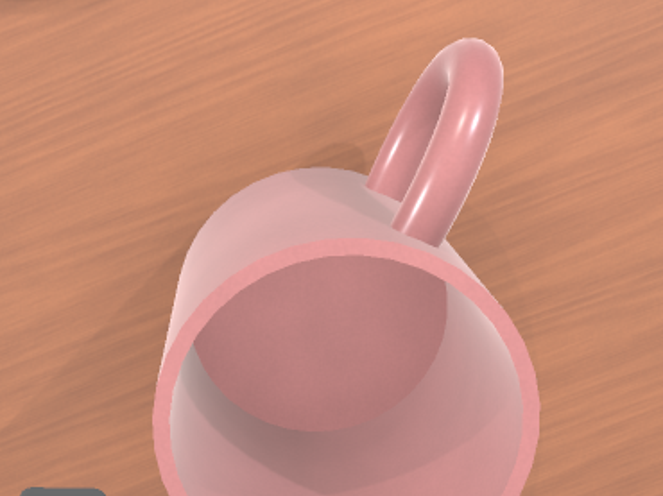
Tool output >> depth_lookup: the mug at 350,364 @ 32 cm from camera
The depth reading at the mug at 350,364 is 32 cm.
